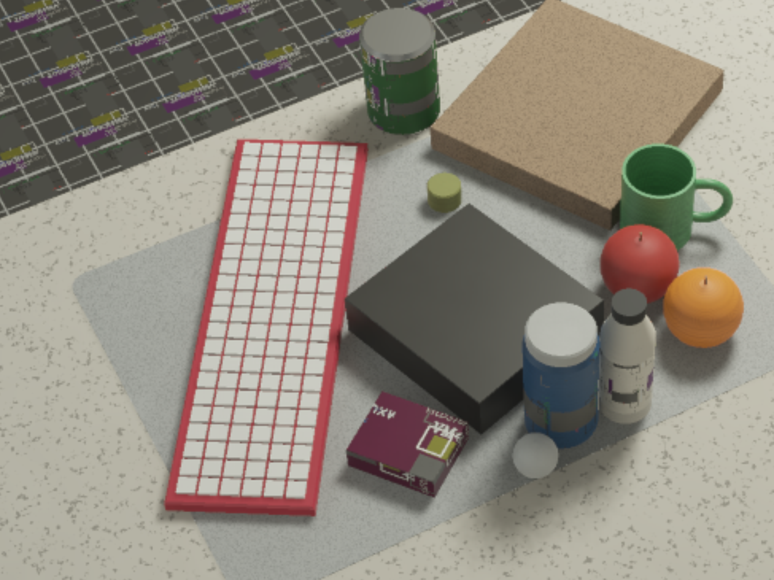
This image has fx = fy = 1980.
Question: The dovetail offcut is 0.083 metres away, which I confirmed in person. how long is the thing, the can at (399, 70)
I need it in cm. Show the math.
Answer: Depth ≈ 195.7 cm
Edge pixels: (394, 8), (407, 134)
Span in pixels = √((407 − 394)² + (134 − 8)²) = 127 px
True span = depth × span in pixels / focal length = 195.7 × 127 / 1980 = 12.6 cm
